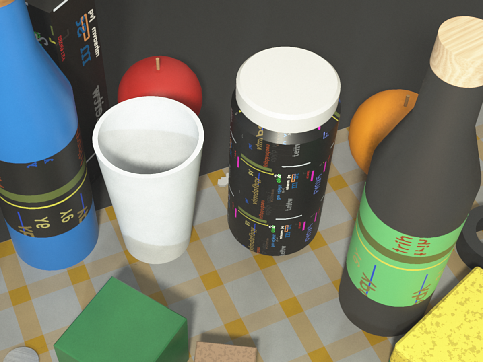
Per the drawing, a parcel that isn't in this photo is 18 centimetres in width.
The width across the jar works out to 6 centimetres.
